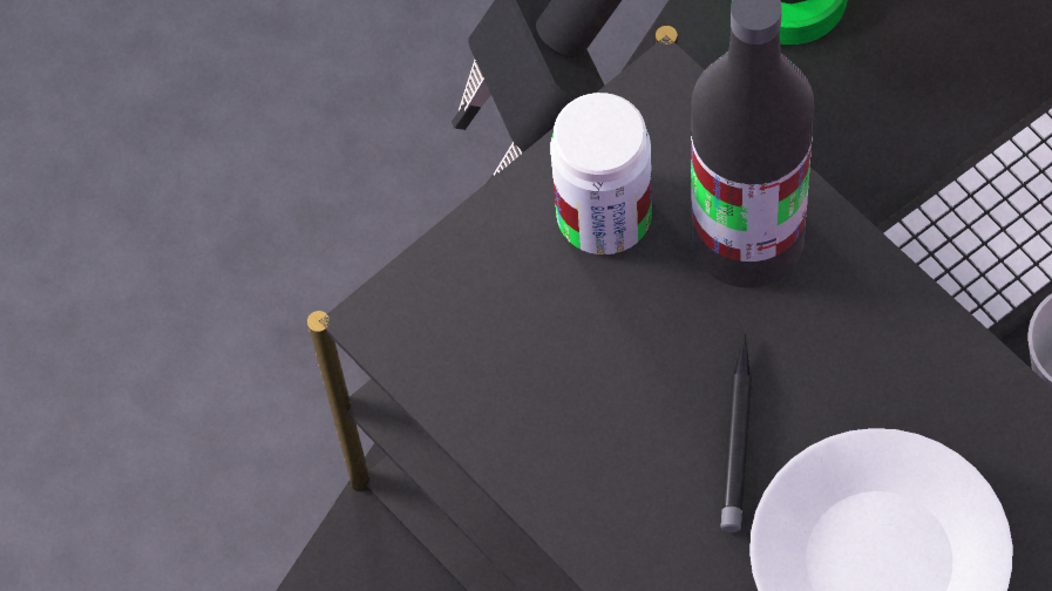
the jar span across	6 cm.
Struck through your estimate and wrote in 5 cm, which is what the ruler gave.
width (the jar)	5 cm.
